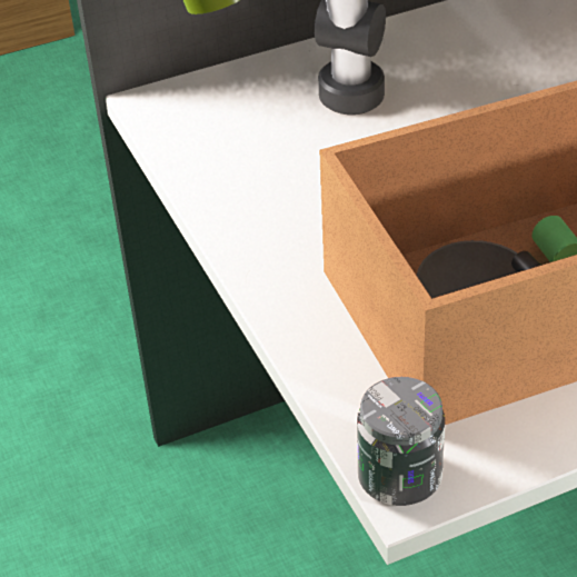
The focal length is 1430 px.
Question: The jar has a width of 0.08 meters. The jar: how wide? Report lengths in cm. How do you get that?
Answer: Physical span ≈ 8.0 cm (as stated)
No estimate is needed, so the answer is 8.0 cm.
